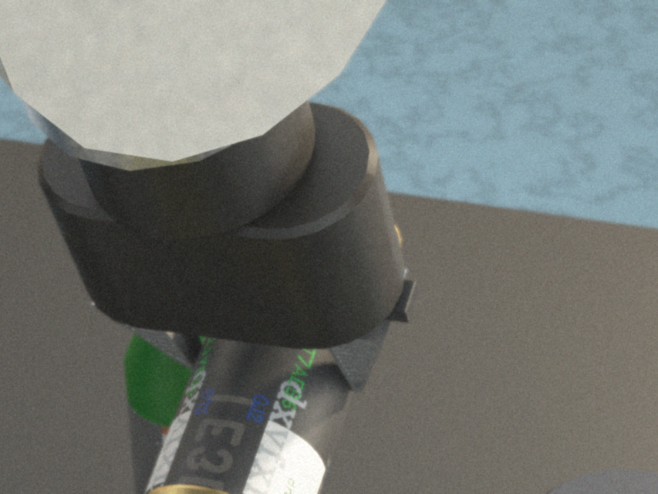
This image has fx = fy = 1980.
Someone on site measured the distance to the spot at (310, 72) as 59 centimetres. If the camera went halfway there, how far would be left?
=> 29.5 centimetres
